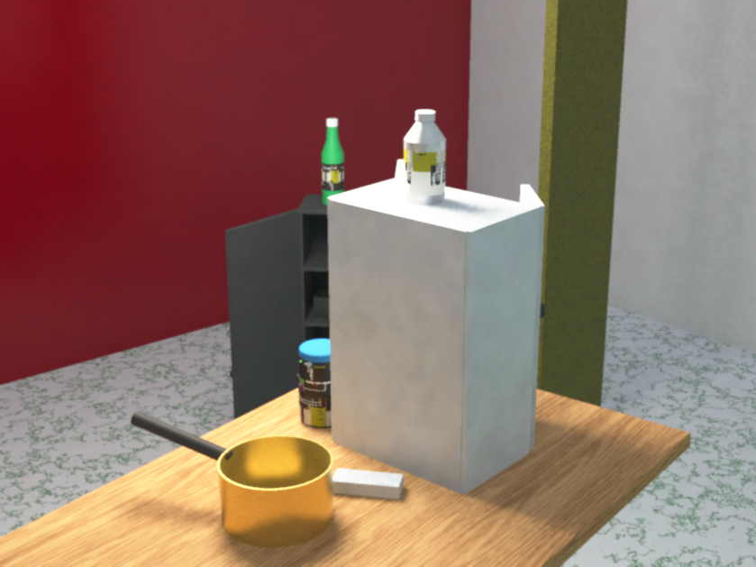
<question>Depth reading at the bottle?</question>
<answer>1.79 meters</answer>
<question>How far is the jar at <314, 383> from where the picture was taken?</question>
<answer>2 meters</answer>
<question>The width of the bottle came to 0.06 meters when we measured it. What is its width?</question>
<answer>0.06 meters</answer>
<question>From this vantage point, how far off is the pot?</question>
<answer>1.73 meters</answer>
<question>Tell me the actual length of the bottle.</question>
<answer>0.14 meters</answer>
